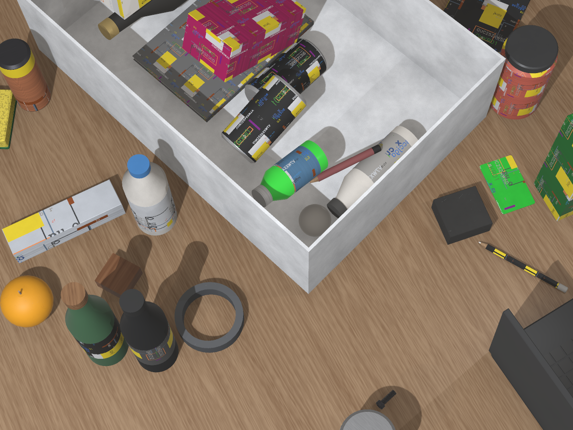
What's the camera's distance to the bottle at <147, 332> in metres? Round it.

Roughly 1.3 m

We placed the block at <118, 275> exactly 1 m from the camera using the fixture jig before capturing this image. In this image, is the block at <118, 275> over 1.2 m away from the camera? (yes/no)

No

